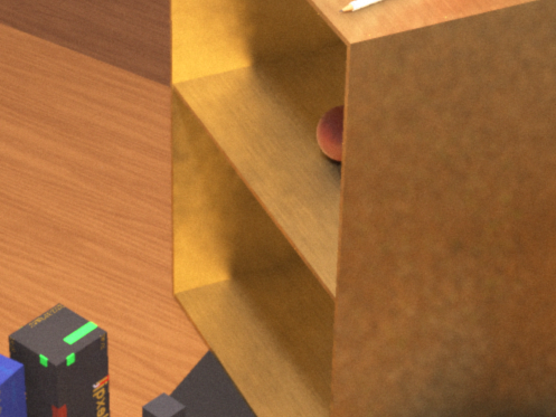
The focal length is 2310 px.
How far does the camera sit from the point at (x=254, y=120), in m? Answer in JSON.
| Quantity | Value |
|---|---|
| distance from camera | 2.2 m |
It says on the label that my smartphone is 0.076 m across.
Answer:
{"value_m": 2.2}
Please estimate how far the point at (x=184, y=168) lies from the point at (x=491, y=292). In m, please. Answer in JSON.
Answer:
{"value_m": 0.4}
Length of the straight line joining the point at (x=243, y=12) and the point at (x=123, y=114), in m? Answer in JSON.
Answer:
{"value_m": 0.5}
